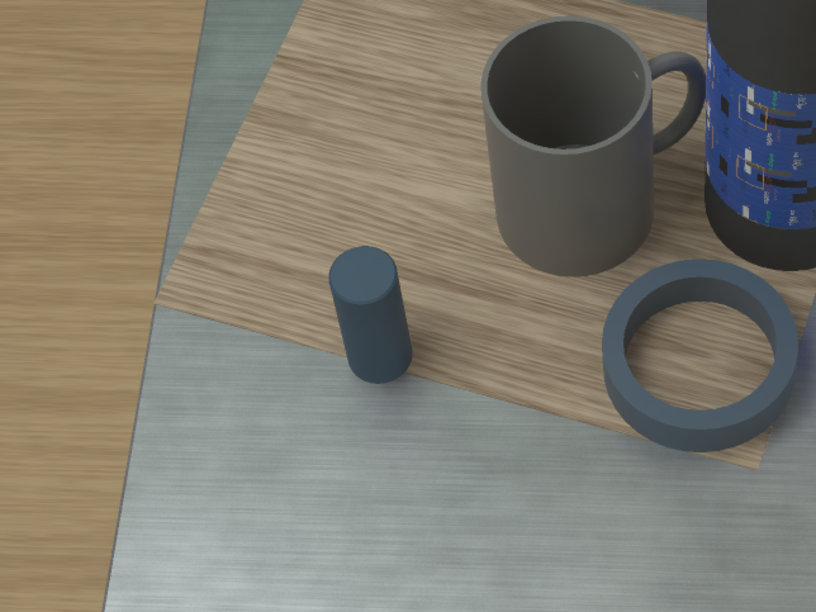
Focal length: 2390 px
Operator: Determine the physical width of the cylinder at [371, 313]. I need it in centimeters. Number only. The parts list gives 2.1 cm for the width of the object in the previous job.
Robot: 3.2
